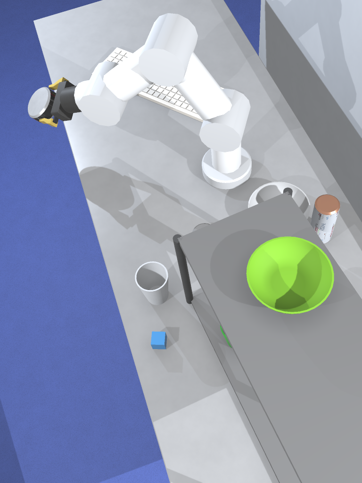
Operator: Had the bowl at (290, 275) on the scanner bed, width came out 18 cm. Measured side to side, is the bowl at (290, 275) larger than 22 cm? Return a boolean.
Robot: False
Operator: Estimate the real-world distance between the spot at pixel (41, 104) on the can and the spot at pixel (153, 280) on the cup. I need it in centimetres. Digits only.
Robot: 69
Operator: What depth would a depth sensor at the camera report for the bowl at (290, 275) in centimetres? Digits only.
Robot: 115
